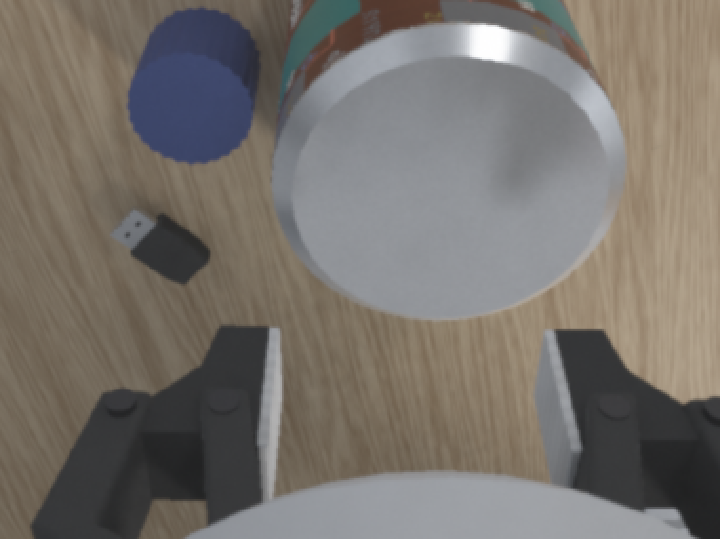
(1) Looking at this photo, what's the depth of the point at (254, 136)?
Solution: Roughly 316 mm from the viewpoint.
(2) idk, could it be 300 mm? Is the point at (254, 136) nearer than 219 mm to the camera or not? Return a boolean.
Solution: false
